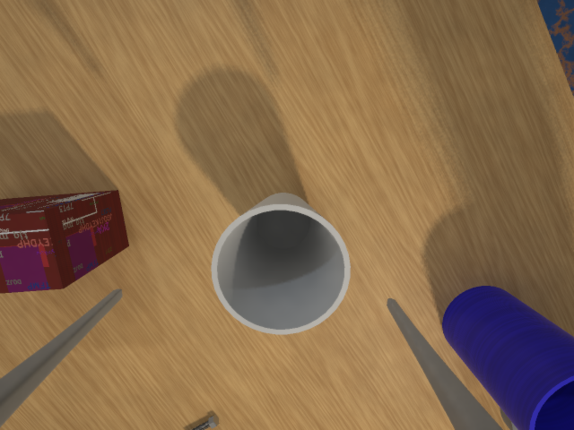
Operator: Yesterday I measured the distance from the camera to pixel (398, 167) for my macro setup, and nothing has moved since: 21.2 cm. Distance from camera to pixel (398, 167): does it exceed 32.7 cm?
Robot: No.
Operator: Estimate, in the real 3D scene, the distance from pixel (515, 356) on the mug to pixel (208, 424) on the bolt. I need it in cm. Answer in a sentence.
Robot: A straight line from pixel (515, 356) on the mug to pixel (208, 424) on the bolt would be 21.7 cm long.
